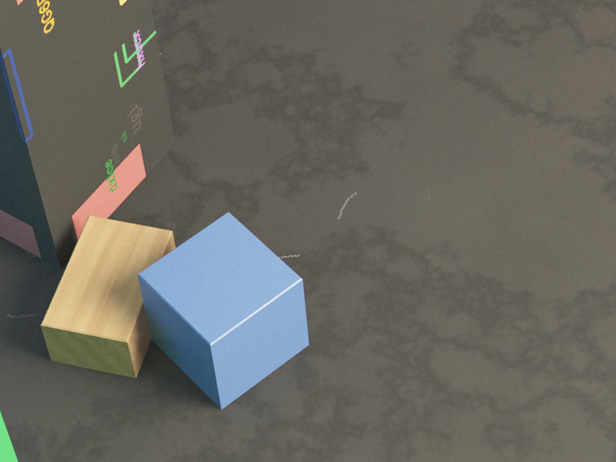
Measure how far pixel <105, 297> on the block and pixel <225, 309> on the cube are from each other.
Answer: 5 centimetres
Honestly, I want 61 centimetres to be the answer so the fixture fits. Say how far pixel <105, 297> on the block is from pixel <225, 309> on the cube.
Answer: 5 centimetres
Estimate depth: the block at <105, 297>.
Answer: 65 centimetres
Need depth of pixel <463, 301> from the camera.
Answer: 67 centimetres
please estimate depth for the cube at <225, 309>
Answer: 63 centimetres
